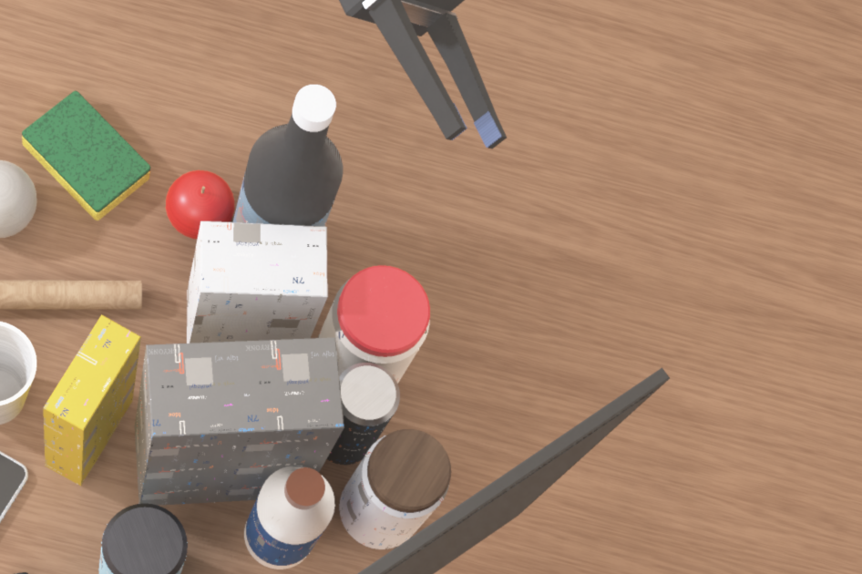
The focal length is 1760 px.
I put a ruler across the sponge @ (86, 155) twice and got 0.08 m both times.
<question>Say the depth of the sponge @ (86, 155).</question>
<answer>Around 1.8 m.</answer>
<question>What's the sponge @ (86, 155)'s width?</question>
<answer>0.08 m.</answer>
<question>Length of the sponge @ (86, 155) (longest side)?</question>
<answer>Around 0.12 m.</answer>
